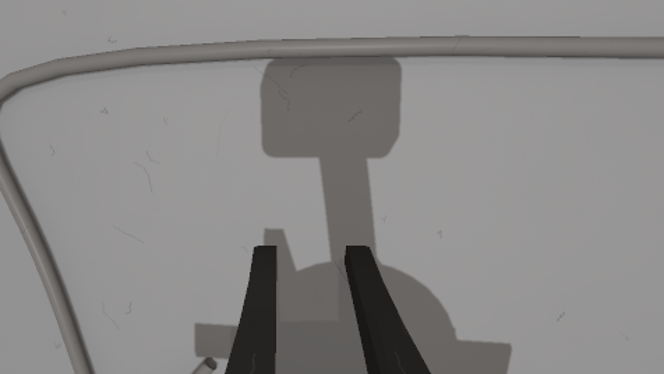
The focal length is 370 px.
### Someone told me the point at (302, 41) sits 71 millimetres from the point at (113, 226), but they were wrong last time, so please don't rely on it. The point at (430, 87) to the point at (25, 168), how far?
148 millimetres

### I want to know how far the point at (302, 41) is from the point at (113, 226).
95 millimetres

